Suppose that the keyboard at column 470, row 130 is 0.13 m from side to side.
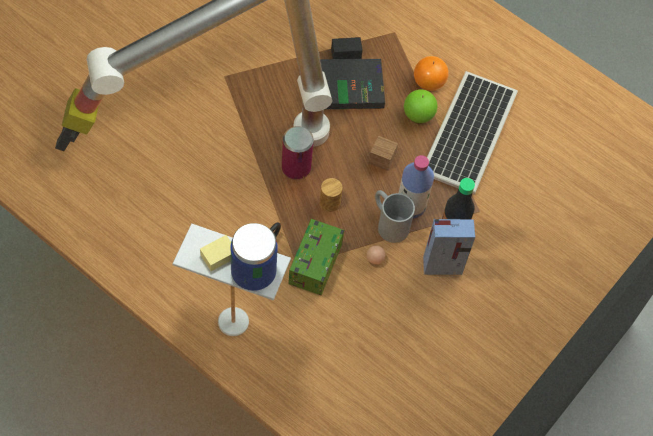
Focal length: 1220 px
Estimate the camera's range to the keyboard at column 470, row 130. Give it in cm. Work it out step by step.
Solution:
Actual size: about 13.0 cm (your figure)
Opposite edges: (443, 121), (496, 143)
Size in the image = sqrt((496 - 443)^2 + (143 - 121)^2) = 57 px
Distance from the camera = focal length * actual size / size in the image = 1220 * 13.0 / 57 = 278.2 cm
